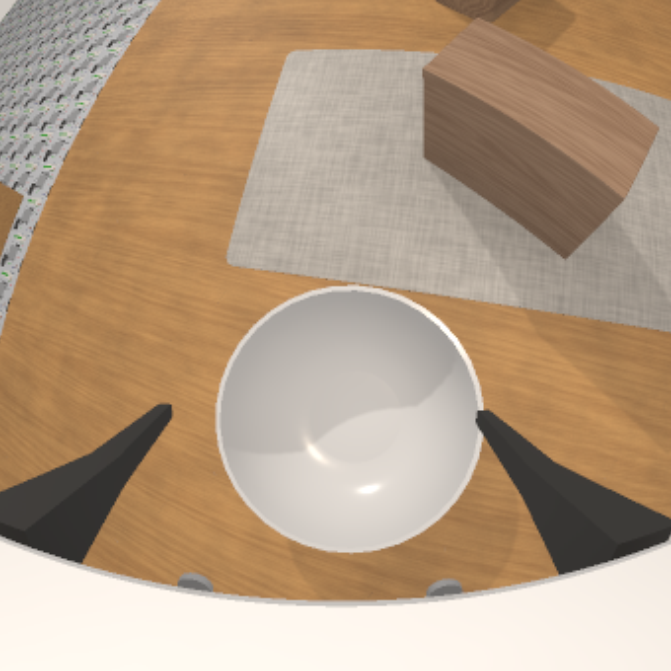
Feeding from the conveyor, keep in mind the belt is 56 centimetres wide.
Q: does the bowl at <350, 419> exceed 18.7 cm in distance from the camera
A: yes
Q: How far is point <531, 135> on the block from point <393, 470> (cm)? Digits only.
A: 21.4
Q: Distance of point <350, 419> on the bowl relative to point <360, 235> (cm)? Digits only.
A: 12.9
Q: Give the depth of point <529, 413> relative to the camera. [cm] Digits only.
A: 25.2
